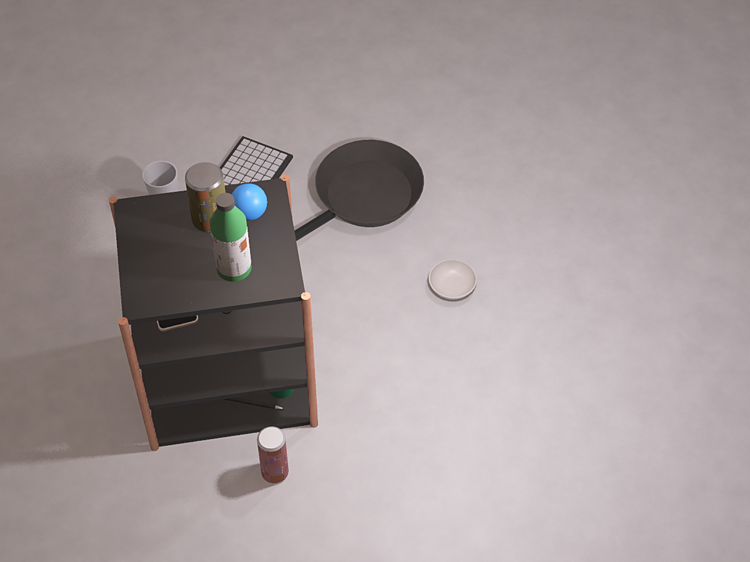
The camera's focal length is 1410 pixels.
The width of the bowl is 0.1 m.
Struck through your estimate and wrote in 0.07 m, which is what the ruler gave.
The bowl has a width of 0.07 m.
